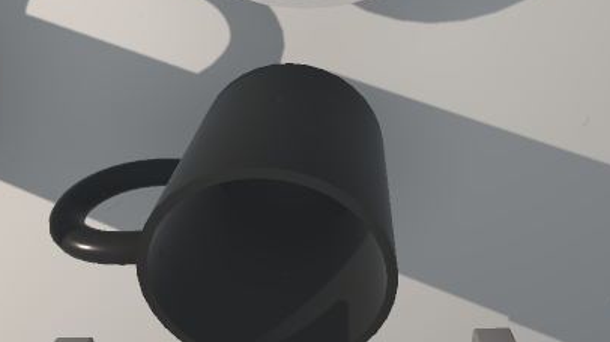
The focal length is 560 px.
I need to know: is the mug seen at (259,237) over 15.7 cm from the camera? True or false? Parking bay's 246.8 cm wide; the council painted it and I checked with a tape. true
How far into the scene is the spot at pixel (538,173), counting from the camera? 21.5 cm
